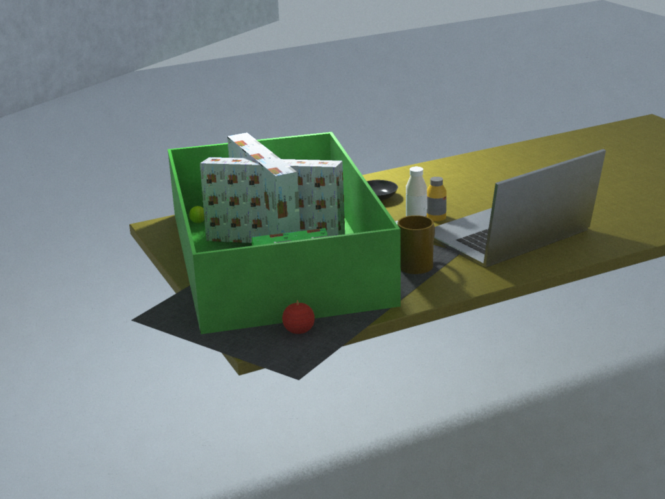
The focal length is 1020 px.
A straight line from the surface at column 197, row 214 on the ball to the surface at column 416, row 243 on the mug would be 0.6 metres long.
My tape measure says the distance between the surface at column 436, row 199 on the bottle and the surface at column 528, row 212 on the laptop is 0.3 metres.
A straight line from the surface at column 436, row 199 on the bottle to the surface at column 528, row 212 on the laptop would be 0.3 metres long.
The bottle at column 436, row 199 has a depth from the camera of 2.6 metres.
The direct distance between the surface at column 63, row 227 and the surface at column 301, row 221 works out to 2.5 metres.
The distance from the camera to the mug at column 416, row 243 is 2.3 metres.
